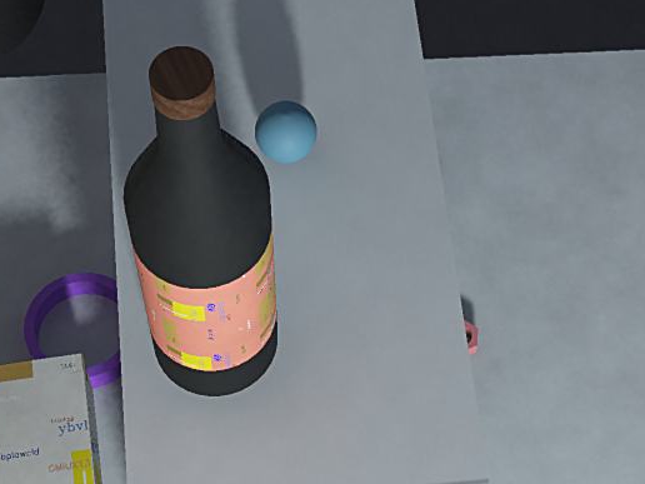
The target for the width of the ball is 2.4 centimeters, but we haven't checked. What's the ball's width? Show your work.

Distance ≈ 109.6 cm
Endpoints: (255, 131), (315, 131)
Apparent size = 315 − 255 = 60 px
Focal length ≈ 1740 px
Physical size = distance × apparent size / focal length = 109.6 × 60 / 1740 = 3.8 cm
